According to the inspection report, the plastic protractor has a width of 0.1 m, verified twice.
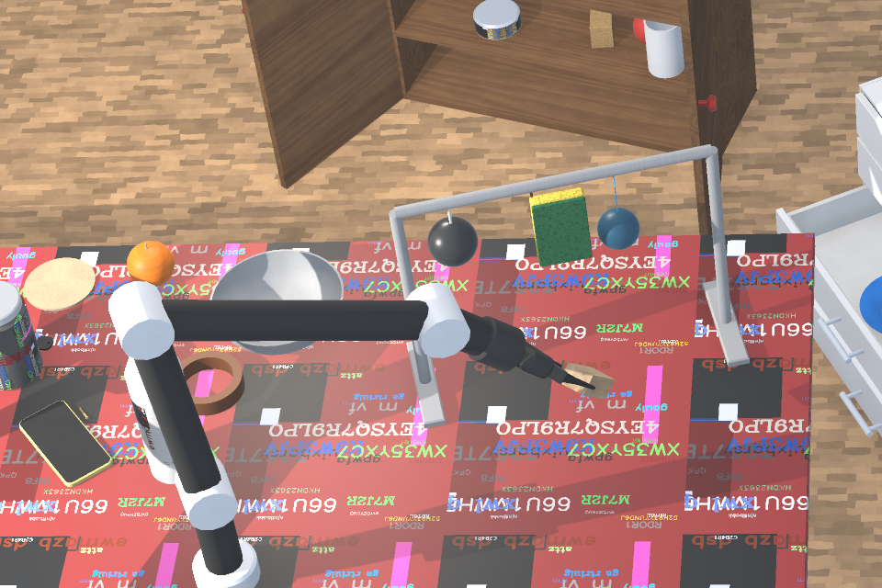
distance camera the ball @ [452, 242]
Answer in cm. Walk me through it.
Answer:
Actual size ≈ 6.4 cm
Edges: (435, 258), (470, 224)
Size in pixels = √((470 − 435)² + (258 − 224)²) = 49 px
Focal length ≈ 3170 px
Depth = focal length × actual size ÷ size in pixels = 3170 × 6.4 ÷ 49 = 414.0 cm
